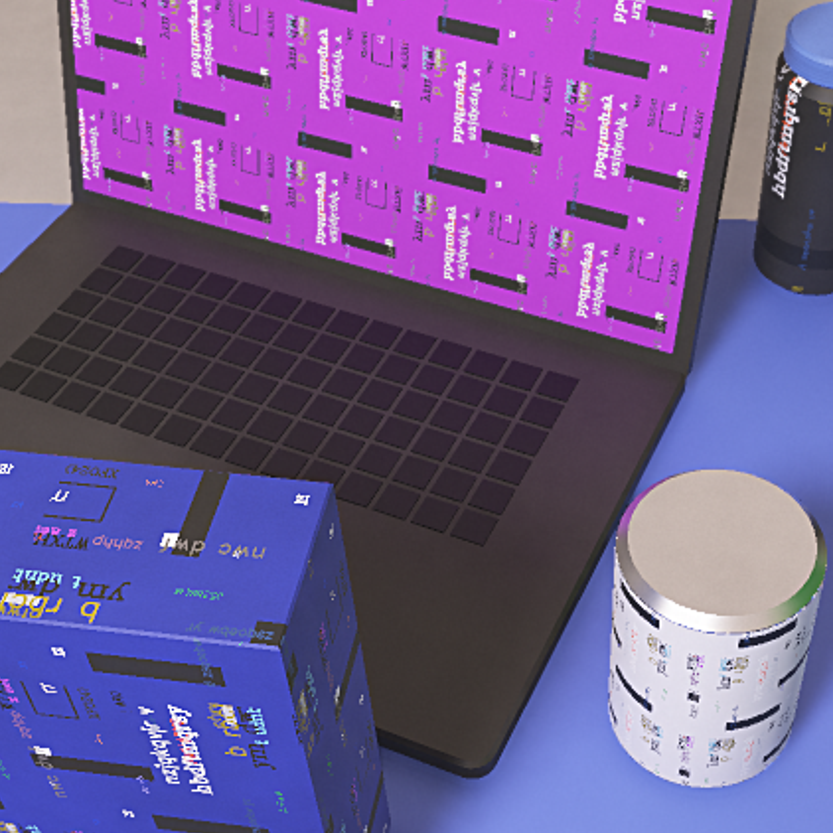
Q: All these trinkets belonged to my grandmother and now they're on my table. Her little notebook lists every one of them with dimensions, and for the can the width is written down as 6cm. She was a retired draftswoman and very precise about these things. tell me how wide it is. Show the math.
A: Actual span: about 6.0 cm (given)
There's nothing to calculate: the width is 6.0 cm.
